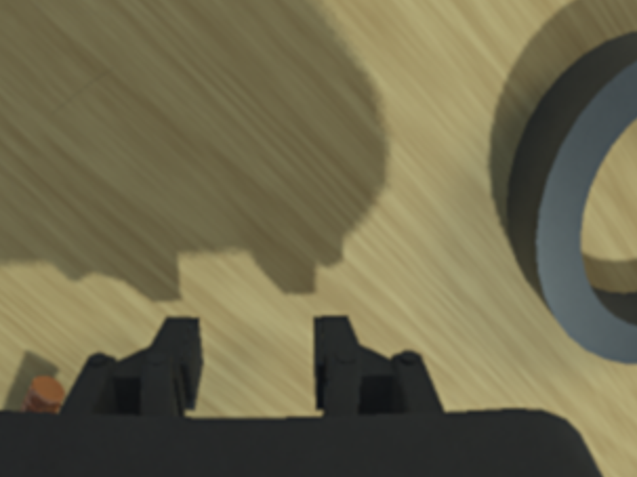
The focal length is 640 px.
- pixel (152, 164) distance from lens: 6.9 inches
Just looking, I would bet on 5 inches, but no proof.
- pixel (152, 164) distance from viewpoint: 6.9 inches
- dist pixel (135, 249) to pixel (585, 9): 5.8 inches
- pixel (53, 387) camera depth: 7.5 inches
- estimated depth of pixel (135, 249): 7.2 inches
